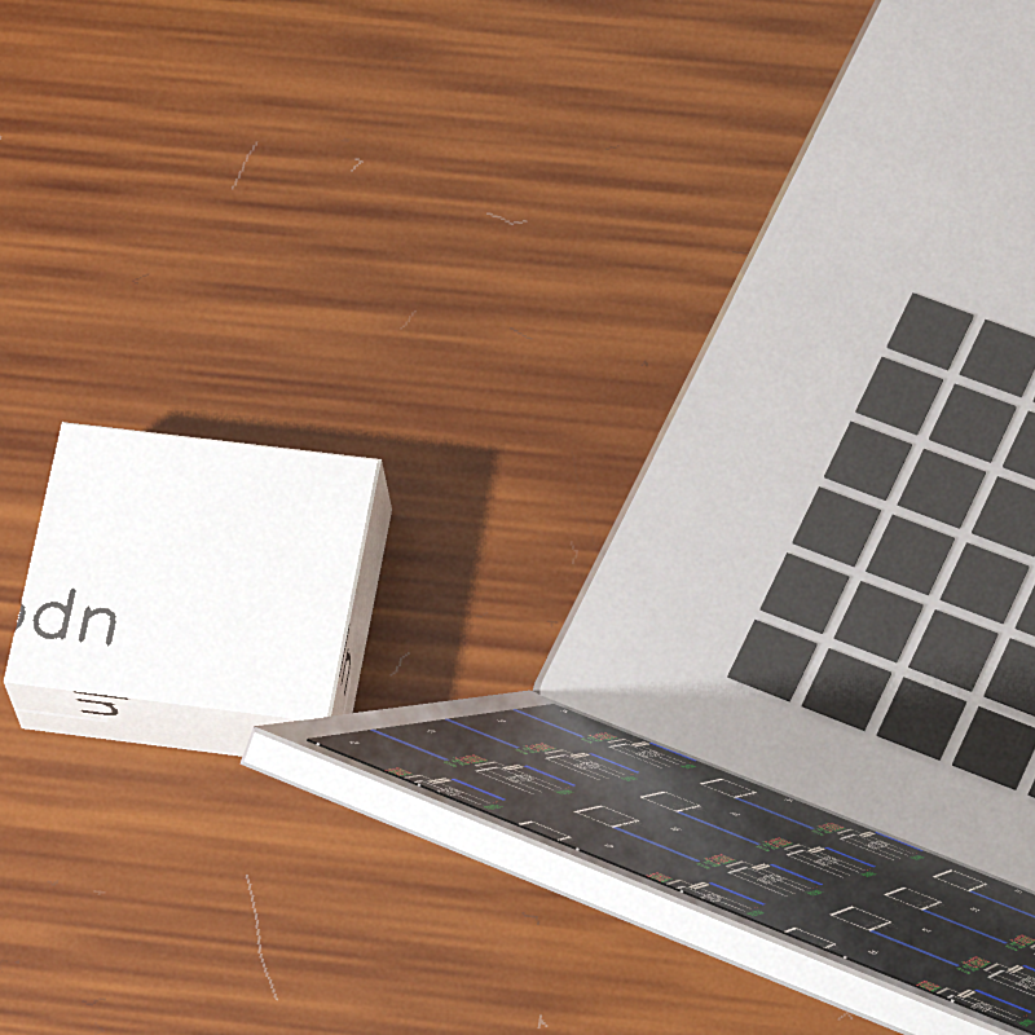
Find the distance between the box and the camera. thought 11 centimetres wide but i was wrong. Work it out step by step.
Actual size ≈ 8.2 cm
Edge pixels: (28, 571), (370, 615)
Size in the image = √((370 − 28)² + (615 − 571)²) = 345 px
Focal length ≈ 5220 px
Depth = focal length × actual size / size in the image = 5220 × 8.2 / 345 = 124.1 cm
